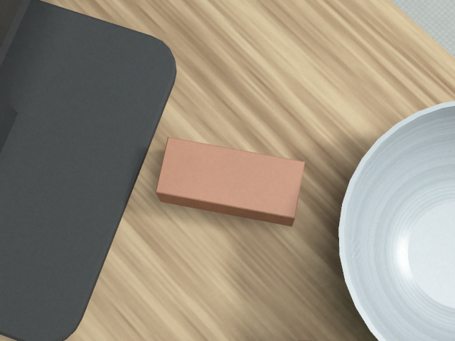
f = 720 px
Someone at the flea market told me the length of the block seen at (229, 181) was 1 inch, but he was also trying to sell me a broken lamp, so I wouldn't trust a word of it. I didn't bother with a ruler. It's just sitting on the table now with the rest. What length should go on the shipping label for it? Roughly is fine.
3 inches end to end.
